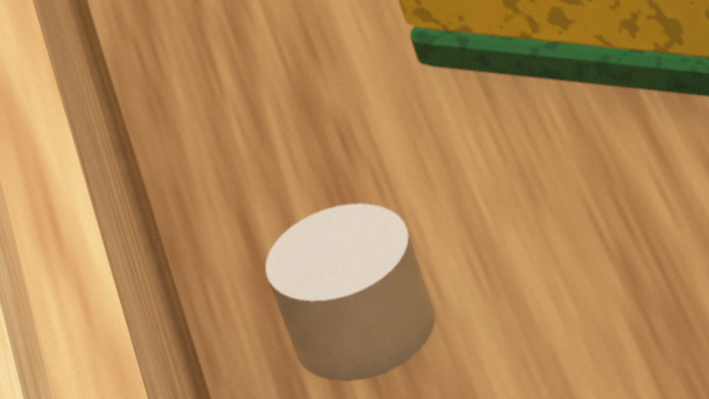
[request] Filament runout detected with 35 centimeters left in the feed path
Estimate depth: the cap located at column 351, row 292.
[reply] 49.5 centimeters
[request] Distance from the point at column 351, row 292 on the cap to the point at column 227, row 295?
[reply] 3.4 centimeters
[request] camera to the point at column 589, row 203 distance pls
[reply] 52 centimeters
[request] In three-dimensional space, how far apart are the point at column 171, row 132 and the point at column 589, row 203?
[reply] 7 centimeters
